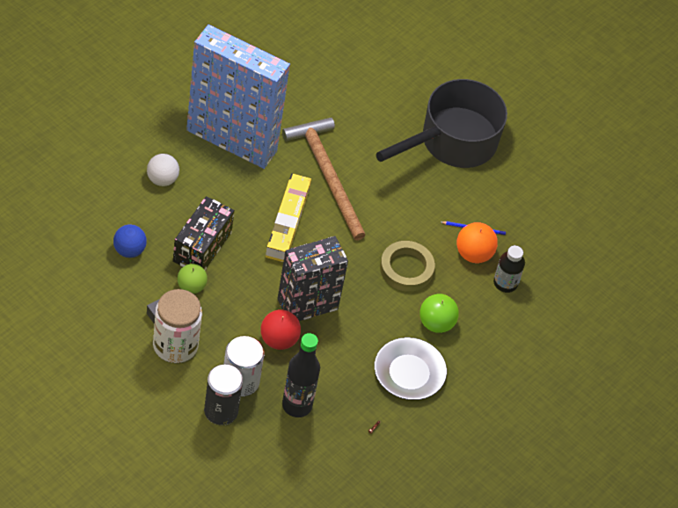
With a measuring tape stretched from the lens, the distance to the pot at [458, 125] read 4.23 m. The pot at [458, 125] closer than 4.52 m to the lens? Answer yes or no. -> yes
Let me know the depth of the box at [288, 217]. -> 4 m
